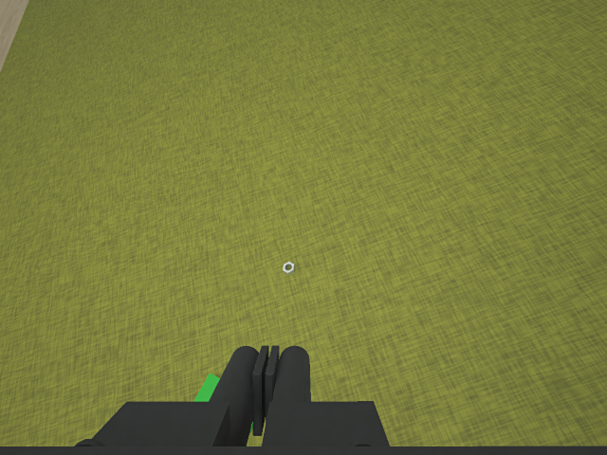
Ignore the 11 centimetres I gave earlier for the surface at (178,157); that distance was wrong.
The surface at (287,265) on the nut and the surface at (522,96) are 28.7 centimetres apart.
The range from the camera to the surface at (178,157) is 48.1 centimetres.
